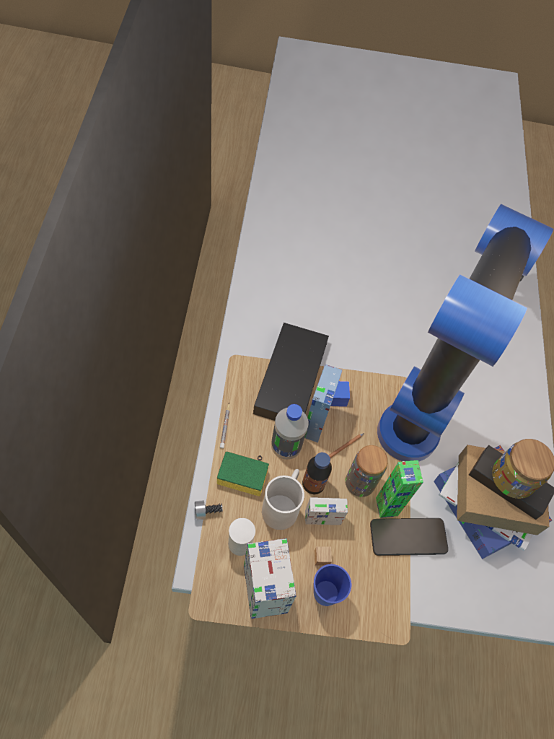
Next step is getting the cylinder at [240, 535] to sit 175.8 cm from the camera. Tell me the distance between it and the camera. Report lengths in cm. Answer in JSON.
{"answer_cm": 127.5}
